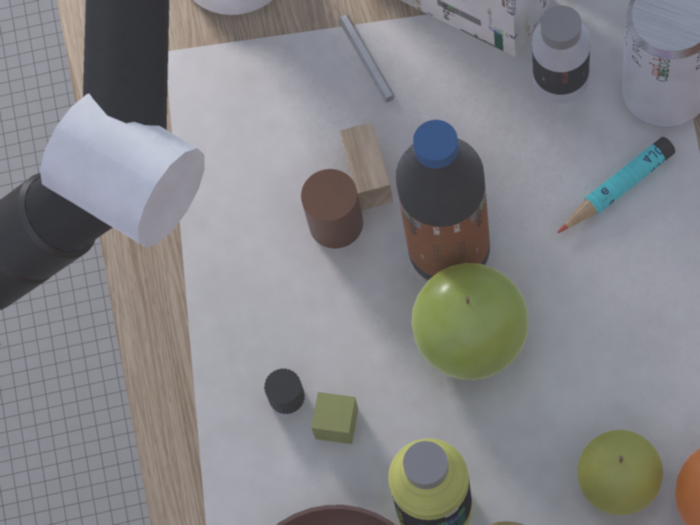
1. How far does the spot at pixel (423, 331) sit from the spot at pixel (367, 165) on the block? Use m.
approx 0.15 meters
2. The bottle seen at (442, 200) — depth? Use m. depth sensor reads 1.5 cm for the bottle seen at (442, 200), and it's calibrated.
About 1.47 meters, going by the photo. Is 1.5 cm a typo?
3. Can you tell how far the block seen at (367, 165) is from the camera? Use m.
1.61 meters, roughly.
